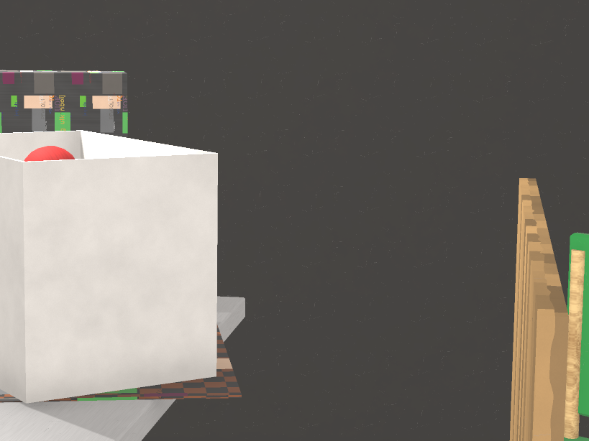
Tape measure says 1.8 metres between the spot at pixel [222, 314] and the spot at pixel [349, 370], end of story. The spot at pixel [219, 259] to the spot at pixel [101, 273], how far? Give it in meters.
2.02 meters
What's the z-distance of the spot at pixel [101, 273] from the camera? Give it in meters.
1 meter
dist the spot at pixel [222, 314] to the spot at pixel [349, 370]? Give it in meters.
1.8 meters
